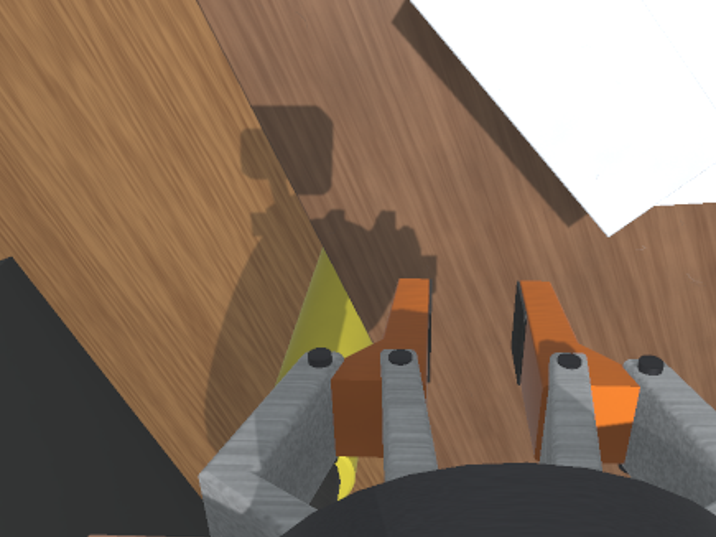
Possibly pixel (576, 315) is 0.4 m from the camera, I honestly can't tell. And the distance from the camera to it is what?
About 0.472 m

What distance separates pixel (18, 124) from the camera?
About 1.155 m

